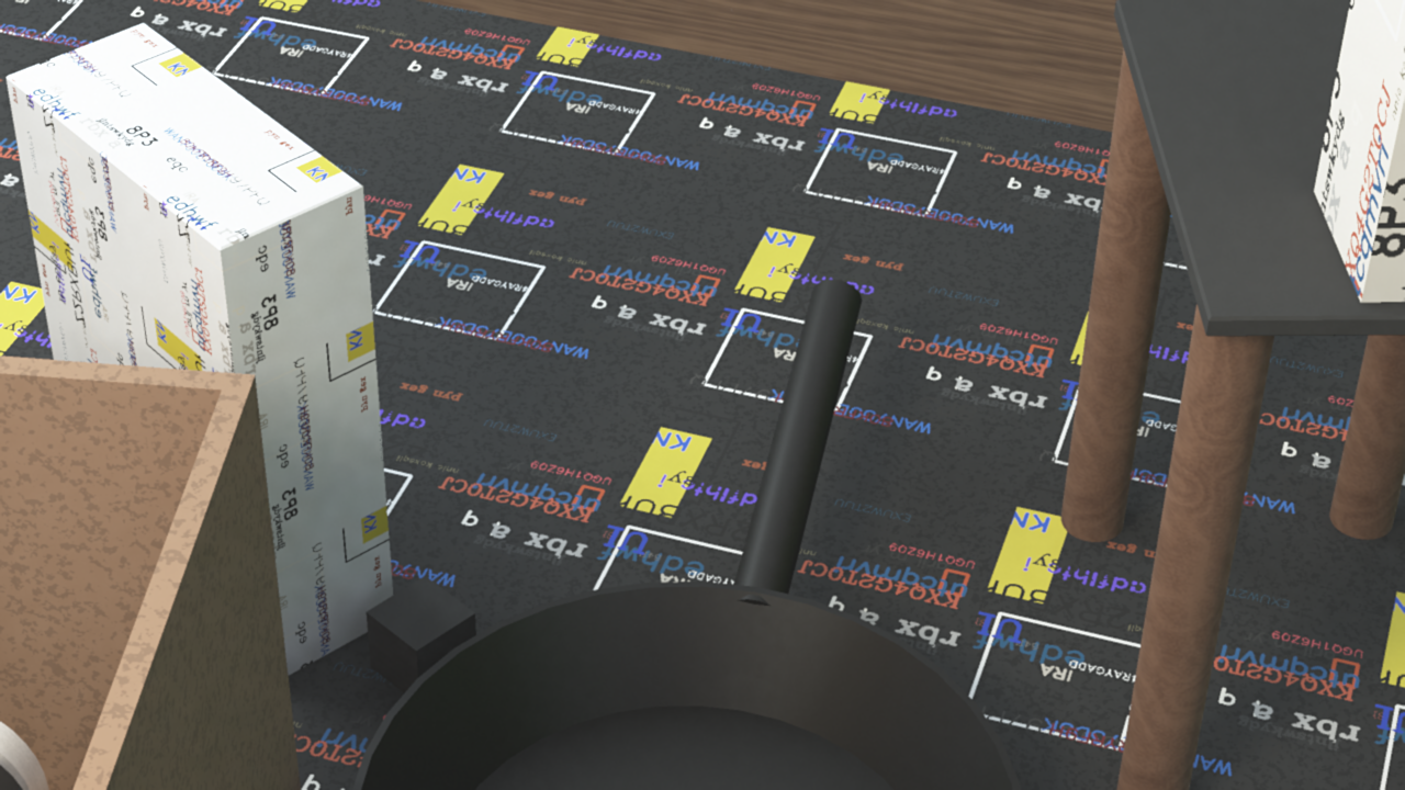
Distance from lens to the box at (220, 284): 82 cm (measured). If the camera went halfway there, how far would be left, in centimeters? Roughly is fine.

Going by the figure you gave, it's 41 cm.

